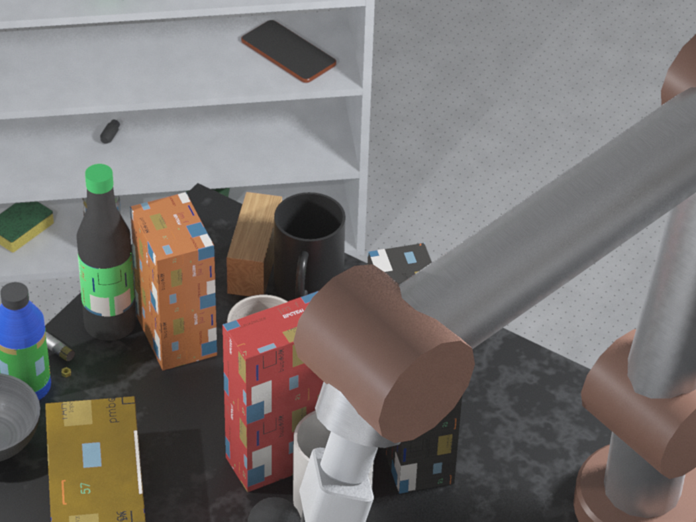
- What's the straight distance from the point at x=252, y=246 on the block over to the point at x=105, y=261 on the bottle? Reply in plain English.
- The 3D distance between the point at x=252, y=246 on the block and the point at x=105, y=261 on the bottle comes to 0.7ft.
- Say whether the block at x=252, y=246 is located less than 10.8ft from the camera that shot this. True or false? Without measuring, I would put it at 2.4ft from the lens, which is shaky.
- true
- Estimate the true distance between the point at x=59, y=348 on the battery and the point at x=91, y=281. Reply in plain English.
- A string stretched from the point at x=59, y=348 on the battery to the point at x=91, y=281 would measure 0.3ft.
